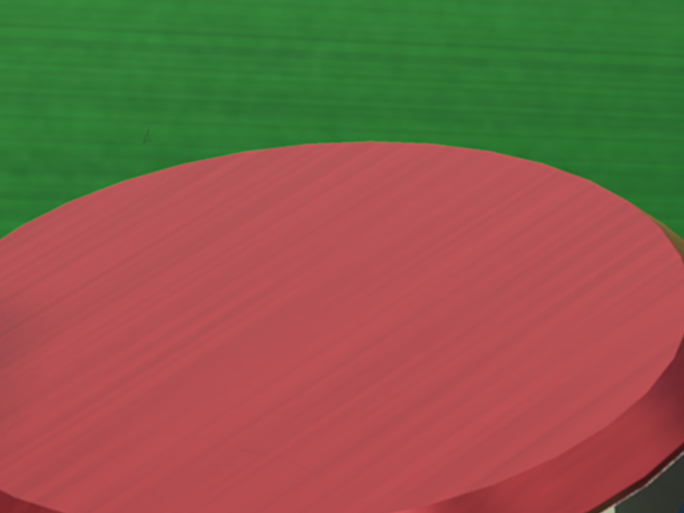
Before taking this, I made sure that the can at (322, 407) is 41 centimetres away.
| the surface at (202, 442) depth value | 41 centimetres |
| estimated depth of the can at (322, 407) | 41 centimetres |
